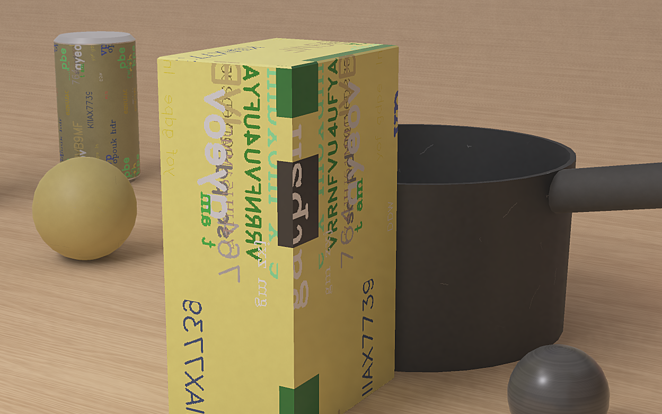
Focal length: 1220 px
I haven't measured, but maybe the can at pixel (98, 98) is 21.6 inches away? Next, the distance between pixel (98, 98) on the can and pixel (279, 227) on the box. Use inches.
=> 20.6
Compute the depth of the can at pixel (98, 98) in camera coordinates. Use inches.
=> 38.6
